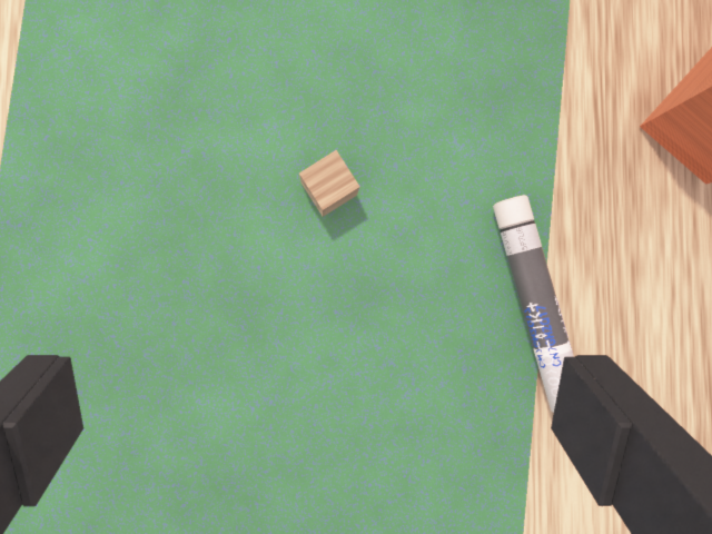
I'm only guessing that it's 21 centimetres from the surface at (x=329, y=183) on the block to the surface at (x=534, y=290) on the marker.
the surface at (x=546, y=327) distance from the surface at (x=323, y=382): 12 centimetres
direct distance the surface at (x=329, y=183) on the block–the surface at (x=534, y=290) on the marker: 12 centimetres
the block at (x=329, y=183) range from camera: 29 centimetres
